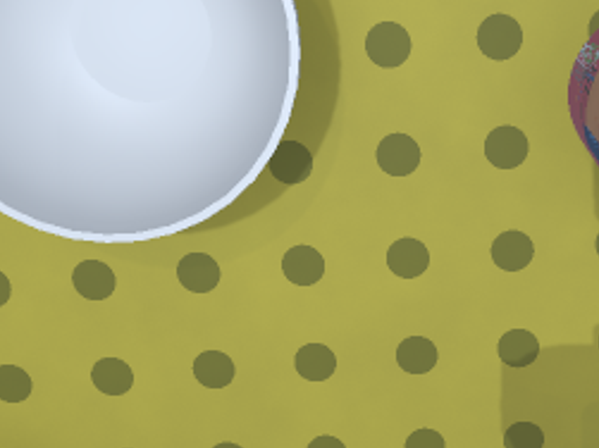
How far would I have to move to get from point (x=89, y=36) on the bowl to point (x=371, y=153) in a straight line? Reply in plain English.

They're about 11.6cm apart.

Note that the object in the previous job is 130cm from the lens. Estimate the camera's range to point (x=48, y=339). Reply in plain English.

It's roughly 45.8cm from the lens.

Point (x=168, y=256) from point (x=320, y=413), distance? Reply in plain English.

It comes to 9.4cm.

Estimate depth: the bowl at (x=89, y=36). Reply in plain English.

It's 41.8cm away.

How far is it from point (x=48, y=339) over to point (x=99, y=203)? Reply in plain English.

I get 8.7cm.

